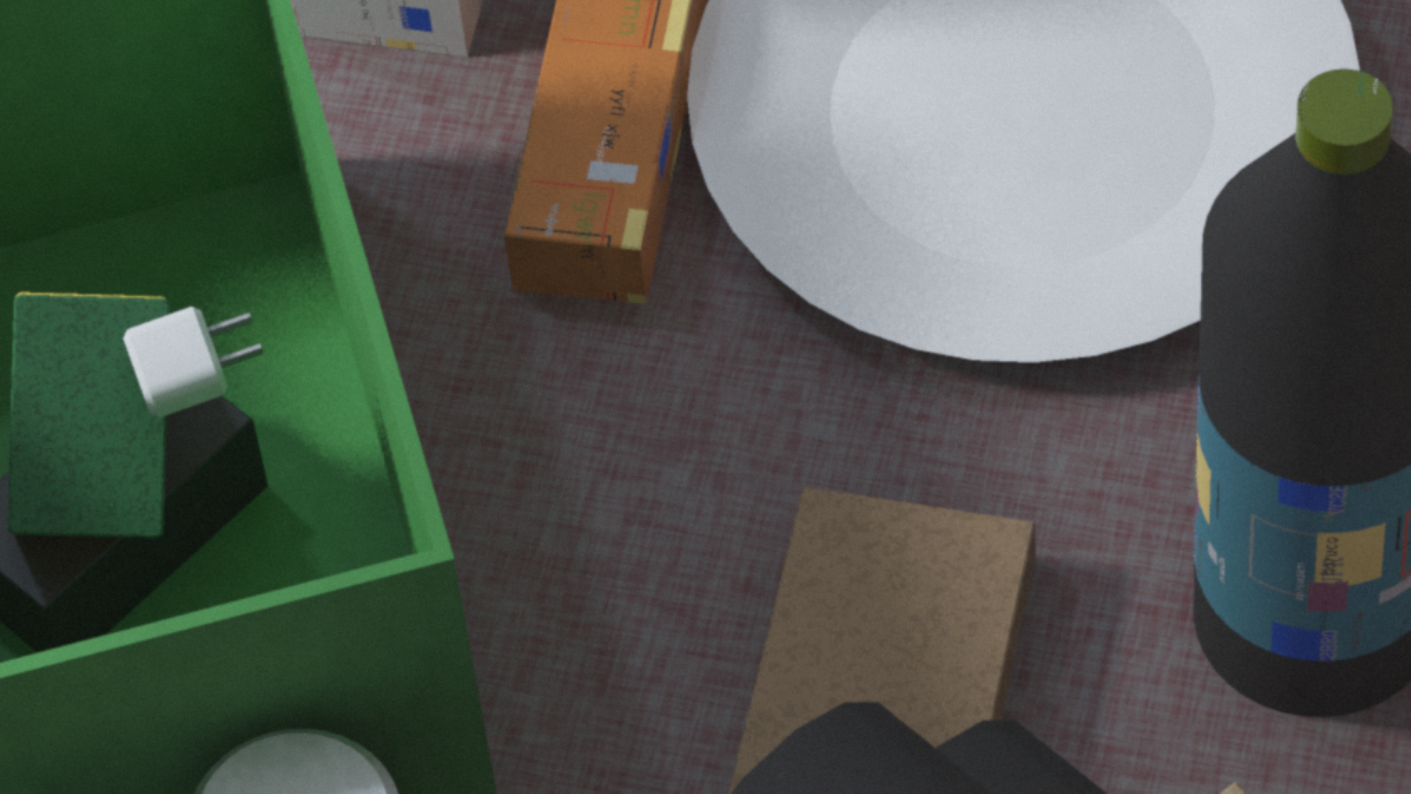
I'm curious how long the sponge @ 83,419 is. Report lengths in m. 0.09 meters
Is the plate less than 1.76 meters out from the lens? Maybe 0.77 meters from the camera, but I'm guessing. no
